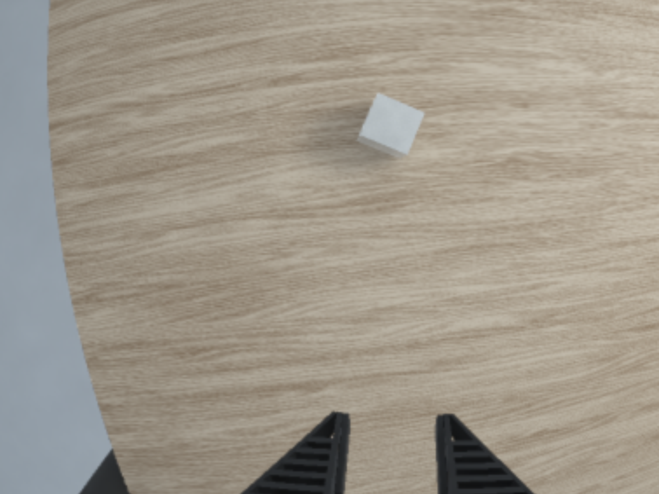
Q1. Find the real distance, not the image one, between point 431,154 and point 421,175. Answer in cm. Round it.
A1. around 2 cm

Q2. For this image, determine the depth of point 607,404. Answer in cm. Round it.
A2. around 38 cm

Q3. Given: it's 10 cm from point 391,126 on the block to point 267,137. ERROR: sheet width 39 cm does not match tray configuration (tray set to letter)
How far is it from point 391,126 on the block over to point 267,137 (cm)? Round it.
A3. 10 cm

